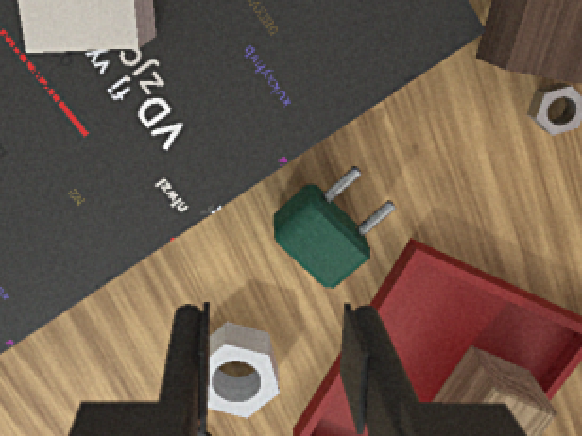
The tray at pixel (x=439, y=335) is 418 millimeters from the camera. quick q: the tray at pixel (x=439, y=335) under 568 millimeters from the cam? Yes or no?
Yes.
